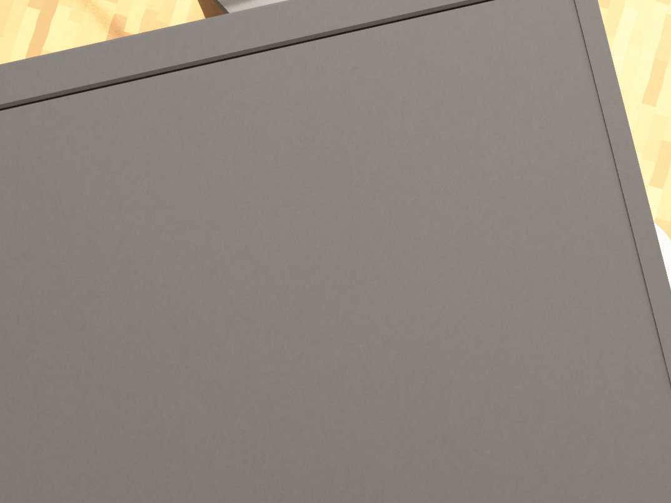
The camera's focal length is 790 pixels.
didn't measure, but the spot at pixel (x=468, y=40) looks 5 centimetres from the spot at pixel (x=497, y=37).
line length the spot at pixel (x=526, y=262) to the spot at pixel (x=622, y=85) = 41 centimetres
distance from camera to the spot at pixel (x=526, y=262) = 24 centimetres
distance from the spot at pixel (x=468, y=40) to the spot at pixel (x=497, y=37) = 1 centimetre
